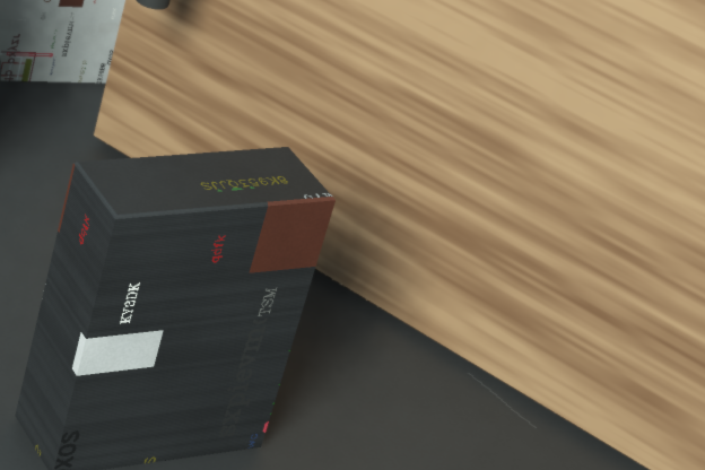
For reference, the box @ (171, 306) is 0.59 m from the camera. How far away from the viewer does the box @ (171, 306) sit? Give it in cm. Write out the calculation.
Depth = 59.0 cm (given)
No estimate is needed, so the answer is 59.0 cm.
